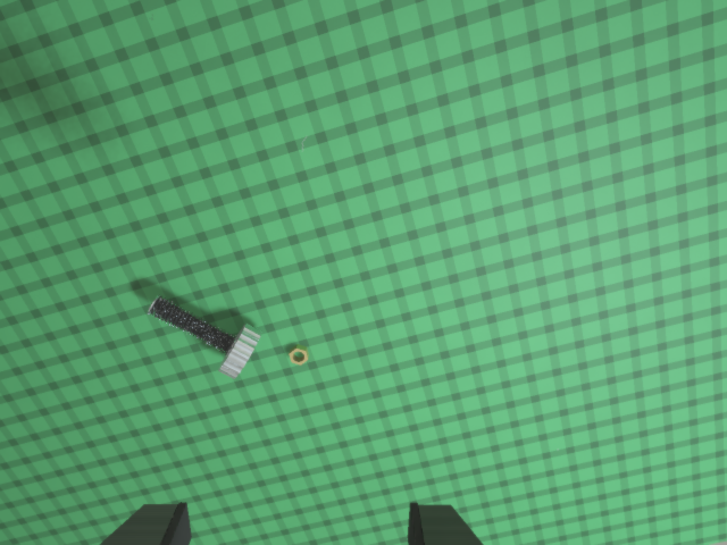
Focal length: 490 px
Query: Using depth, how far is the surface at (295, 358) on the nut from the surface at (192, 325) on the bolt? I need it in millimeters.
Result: ~60 mm
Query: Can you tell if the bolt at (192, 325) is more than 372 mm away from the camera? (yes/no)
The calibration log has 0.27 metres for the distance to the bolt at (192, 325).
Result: no
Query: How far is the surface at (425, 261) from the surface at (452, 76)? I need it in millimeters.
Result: 97 mm
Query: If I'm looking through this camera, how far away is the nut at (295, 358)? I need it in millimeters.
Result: That's 297 mm.
